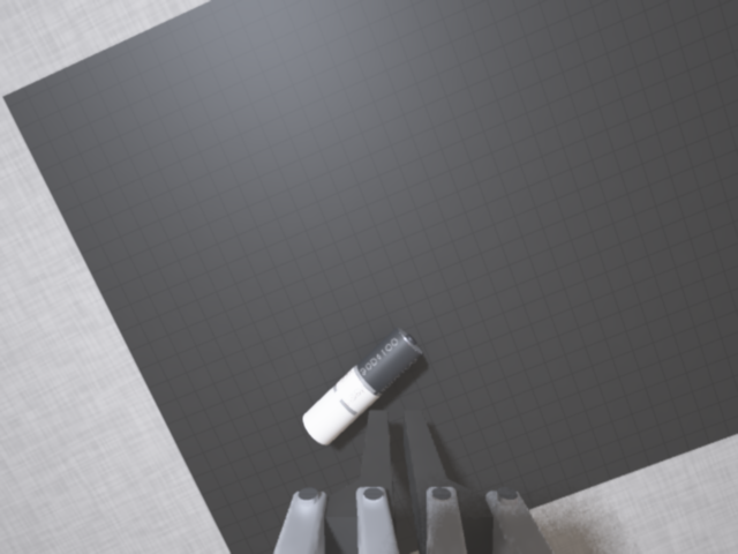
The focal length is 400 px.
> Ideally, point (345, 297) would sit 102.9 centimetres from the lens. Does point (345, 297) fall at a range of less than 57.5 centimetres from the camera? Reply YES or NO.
YES.
